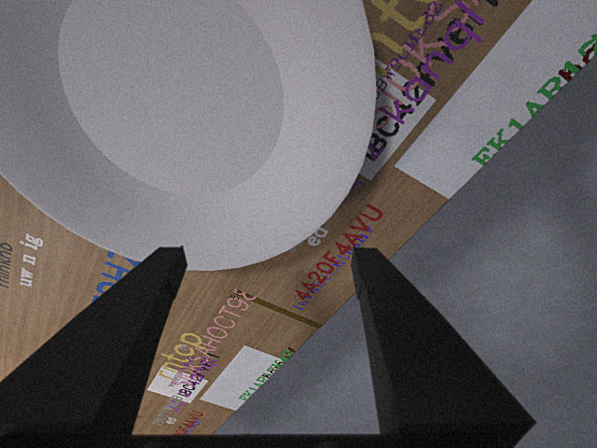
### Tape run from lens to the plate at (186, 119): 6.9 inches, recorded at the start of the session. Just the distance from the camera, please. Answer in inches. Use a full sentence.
Relative to the camera, the plate at (186, 119) sits at a depth of 6.9 inches.

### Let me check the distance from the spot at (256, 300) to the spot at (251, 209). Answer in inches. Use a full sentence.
The Euclidean distance from the spot at (256, 300) to the spot at (251, 209) measures 3.5 inches.

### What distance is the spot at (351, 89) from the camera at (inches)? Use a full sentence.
The distance between the lens and the spot at (351, 89) is 5.8 inches.

